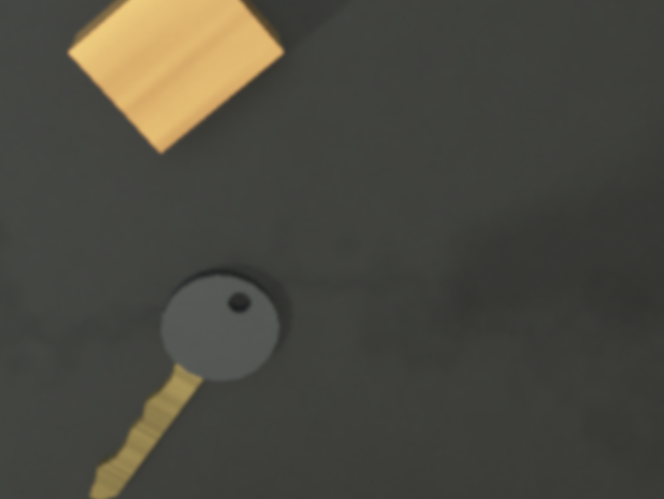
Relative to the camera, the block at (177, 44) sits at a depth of 16.1 cm.
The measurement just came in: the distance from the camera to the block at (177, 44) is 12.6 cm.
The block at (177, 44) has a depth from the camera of 12.6 cm.
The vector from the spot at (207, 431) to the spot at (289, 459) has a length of 1.3 cm.
